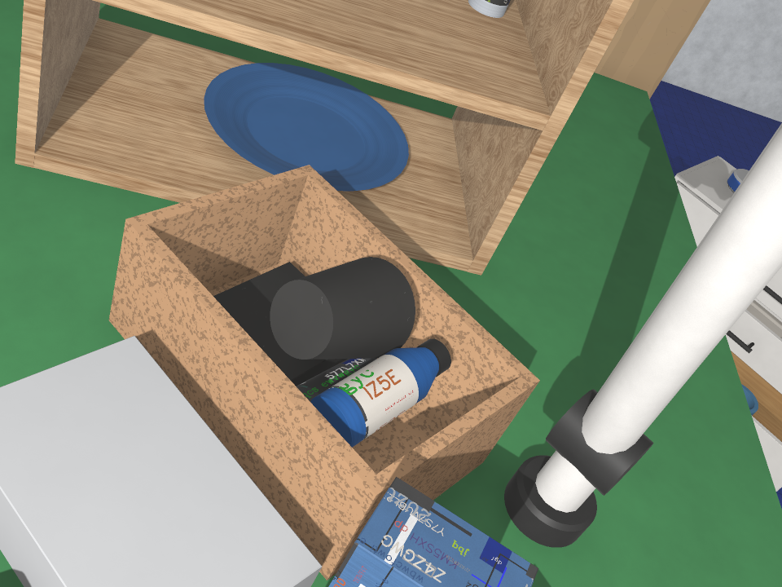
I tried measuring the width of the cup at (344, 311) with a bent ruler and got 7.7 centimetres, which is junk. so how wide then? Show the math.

Depth ~ 67.9 cm
Edge pixels: (328, 269), (357, 357)
Size in the image = sqrt((357 - 328)**2 + (357 - 269)**2) = 93 px
Focal length ~ 860 px
Real size = depth * size in the image / focal length = 67.9 * 93 / 860 = 7.3 cm
